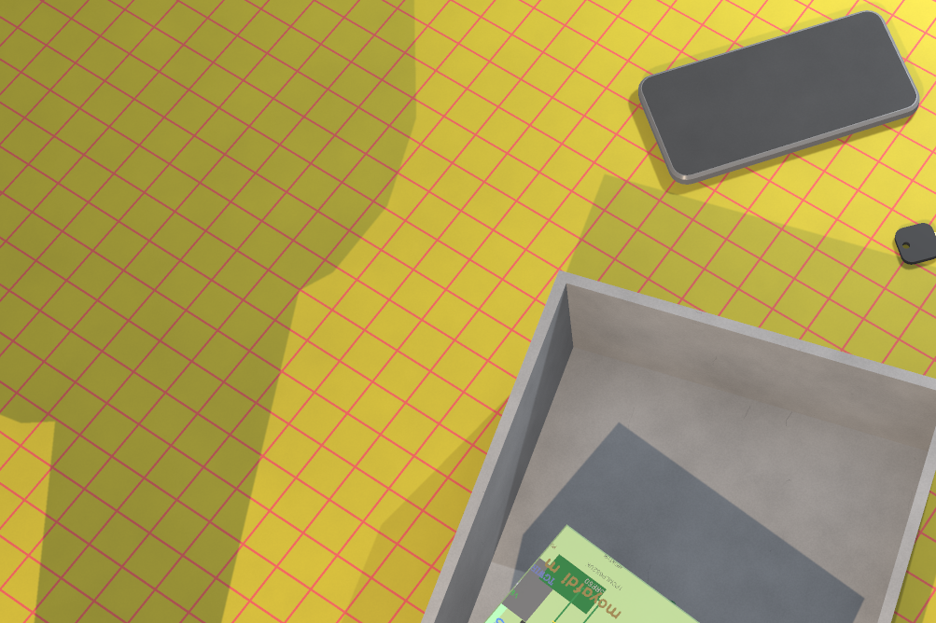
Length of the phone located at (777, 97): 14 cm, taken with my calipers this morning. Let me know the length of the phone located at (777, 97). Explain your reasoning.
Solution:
Actual size ≈ 14.0 cm (from the question)
So the length is 14.0 cm.
